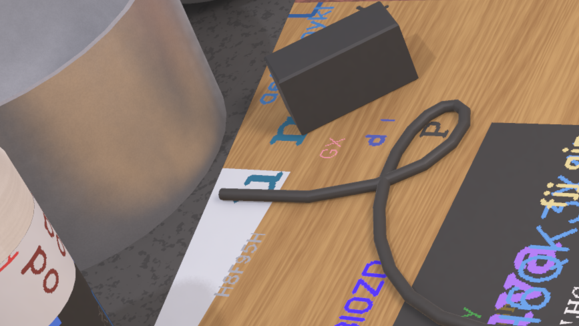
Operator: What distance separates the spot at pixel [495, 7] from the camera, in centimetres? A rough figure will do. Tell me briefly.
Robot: Depth: 67 cm.
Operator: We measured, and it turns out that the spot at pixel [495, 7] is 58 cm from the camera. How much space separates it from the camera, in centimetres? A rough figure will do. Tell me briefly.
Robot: According to the information above, 58 cm.
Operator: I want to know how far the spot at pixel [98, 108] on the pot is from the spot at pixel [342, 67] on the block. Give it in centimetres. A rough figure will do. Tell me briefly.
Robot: Straight line: 10 cm.
